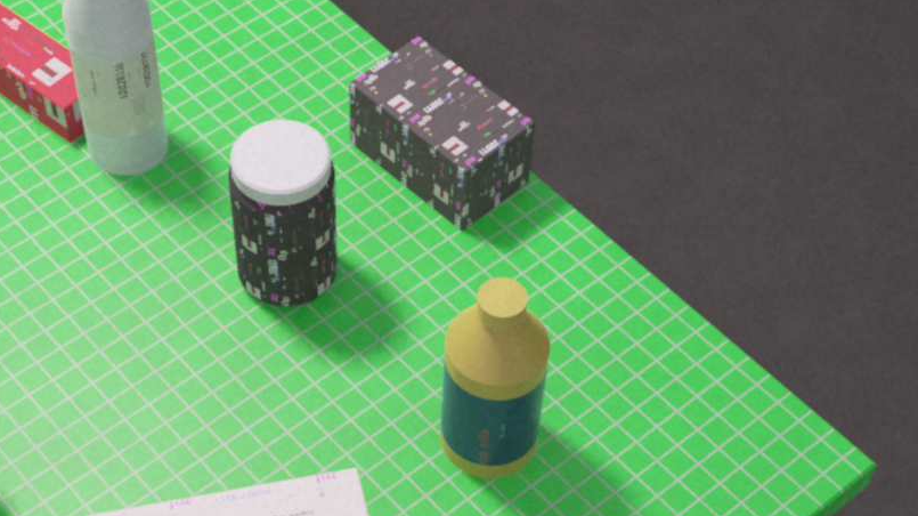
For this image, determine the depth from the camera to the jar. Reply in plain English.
It's roughly 1145 mm from the lens.

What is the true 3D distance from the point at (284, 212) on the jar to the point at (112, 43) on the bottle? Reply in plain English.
It comes to 177 mm.

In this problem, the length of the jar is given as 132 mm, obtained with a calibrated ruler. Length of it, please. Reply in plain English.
It's 132 mm long.

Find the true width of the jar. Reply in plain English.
69 mm

